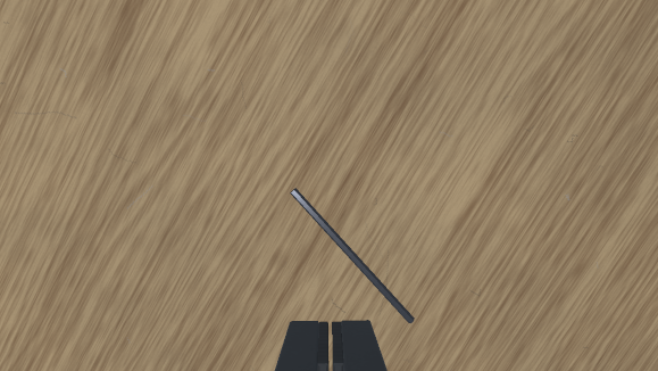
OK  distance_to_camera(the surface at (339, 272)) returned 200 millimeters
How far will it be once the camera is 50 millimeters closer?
150 millimeters
